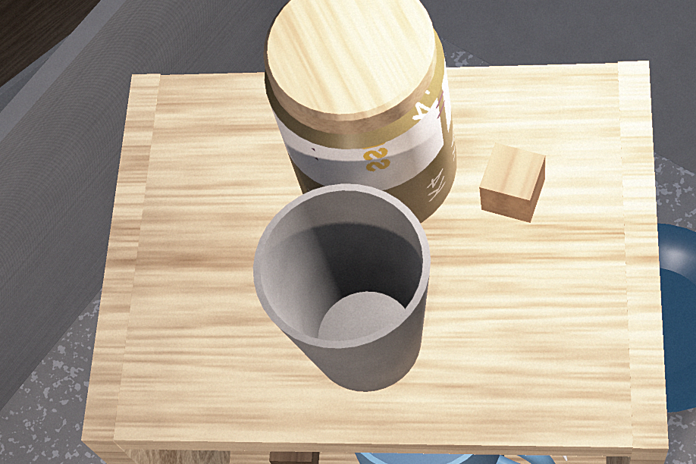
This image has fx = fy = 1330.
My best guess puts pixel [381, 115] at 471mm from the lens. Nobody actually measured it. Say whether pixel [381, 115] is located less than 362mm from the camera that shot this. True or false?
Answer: False
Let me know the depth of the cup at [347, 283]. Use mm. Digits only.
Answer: 599
